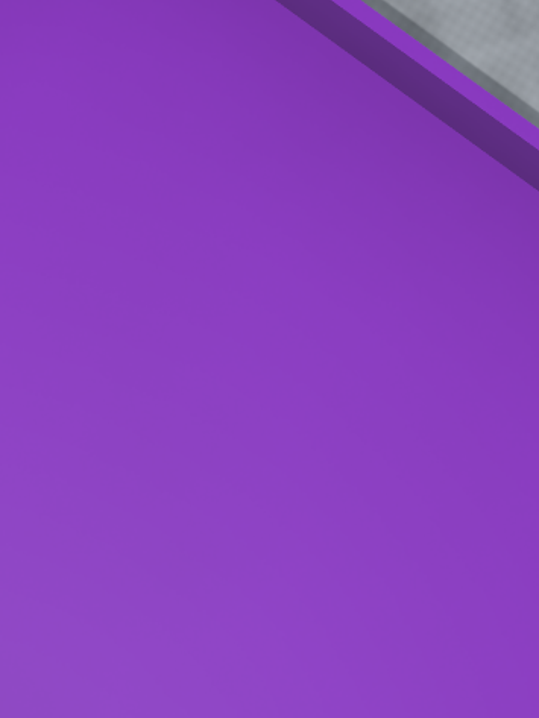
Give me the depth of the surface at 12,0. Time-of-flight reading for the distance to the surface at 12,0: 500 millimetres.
500 millimetres
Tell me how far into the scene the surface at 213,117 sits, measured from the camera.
approximately 494 millimetres
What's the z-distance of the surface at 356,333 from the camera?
approximately 485 millimetres
